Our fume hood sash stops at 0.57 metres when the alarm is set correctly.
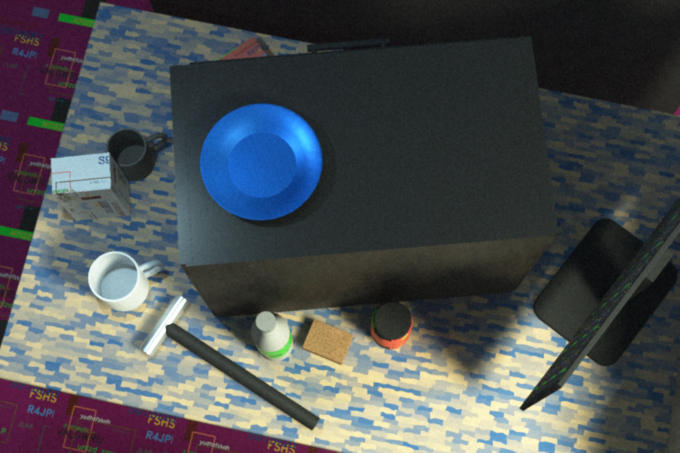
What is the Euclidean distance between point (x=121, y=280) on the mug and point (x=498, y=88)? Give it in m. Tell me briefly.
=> I'd say 0.75 metres.
